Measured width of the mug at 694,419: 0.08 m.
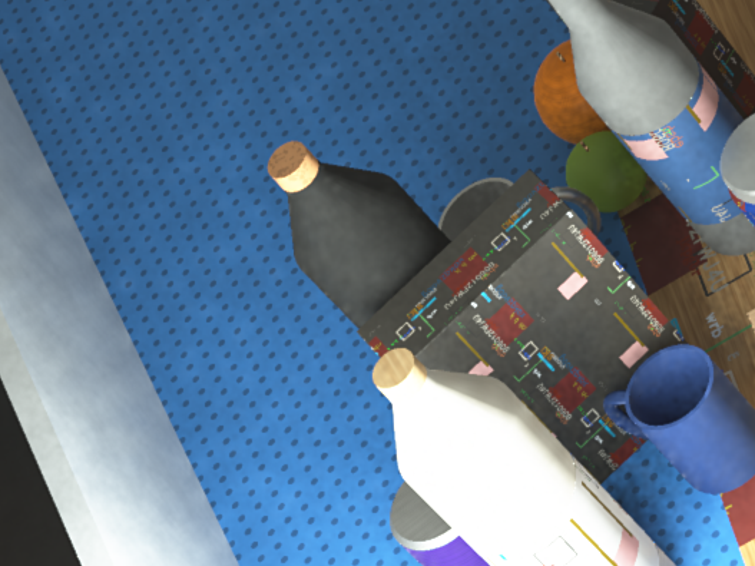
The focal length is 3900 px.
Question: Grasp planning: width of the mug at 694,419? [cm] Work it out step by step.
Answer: Real size = 8.0 cm (given)
Answer: 8.0 cm
